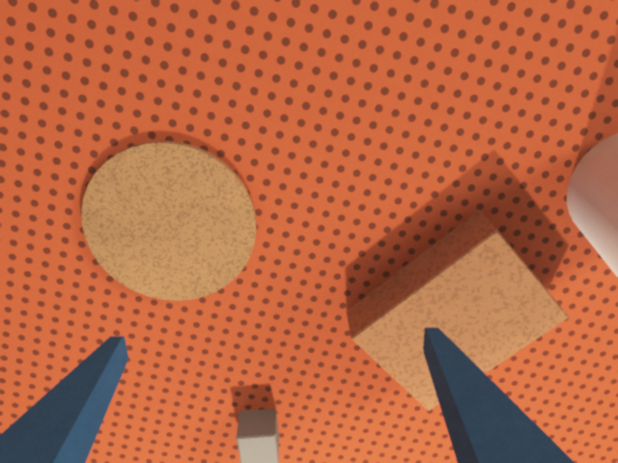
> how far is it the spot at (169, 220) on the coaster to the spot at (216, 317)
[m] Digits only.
0.065
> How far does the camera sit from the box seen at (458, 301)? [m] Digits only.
0.277
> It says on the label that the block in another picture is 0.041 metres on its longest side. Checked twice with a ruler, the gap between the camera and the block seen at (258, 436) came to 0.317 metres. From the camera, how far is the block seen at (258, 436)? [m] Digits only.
0.317
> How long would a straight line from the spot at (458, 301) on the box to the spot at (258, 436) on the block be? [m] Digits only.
0.14
